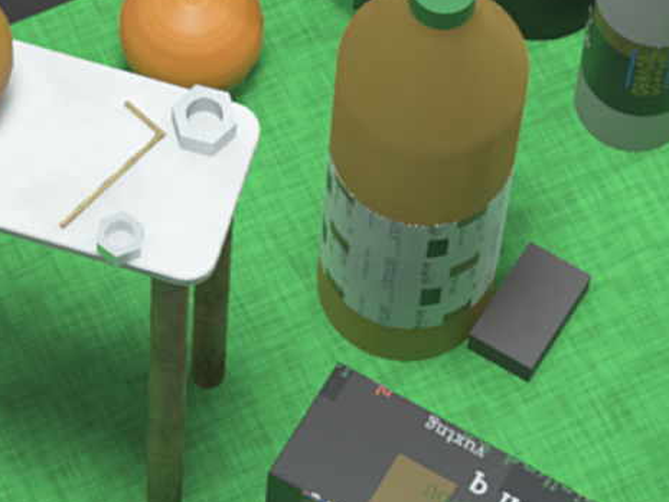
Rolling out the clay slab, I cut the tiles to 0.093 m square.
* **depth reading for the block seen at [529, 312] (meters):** 2.33
